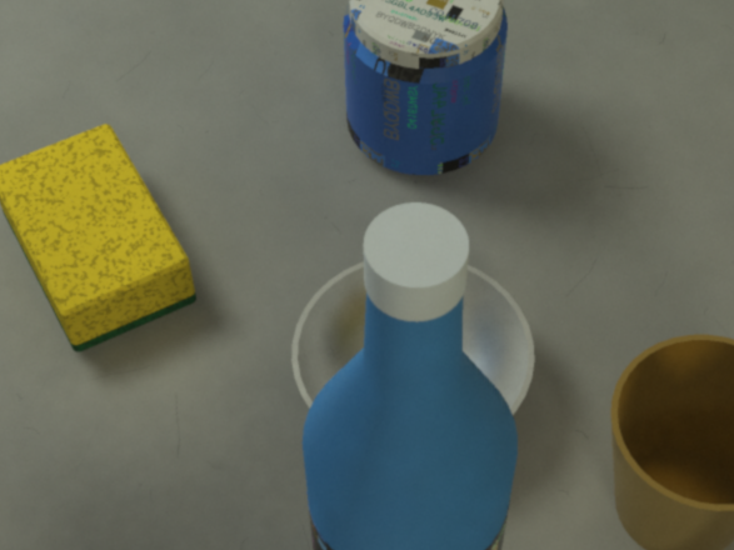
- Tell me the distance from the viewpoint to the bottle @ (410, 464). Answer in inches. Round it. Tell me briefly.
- Roughly 18 inches from the viewpoint.
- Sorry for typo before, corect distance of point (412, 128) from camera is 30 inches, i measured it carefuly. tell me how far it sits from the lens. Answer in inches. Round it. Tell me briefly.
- The depth is 30 inches.
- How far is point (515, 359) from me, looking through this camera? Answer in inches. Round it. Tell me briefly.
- The camera is 28 inches from point (515, 359).
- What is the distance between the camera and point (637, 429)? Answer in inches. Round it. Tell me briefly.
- 26 inches.
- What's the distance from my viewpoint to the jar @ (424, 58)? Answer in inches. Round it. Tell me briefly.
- The camera is 28 inches from the jar @ (424, 58).
